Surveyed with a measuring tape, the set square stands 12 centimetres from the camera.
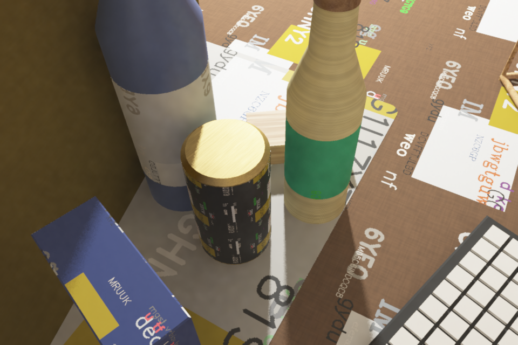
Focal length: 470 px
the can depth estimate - 32.7 centimetres
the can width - 6.3 centimetres
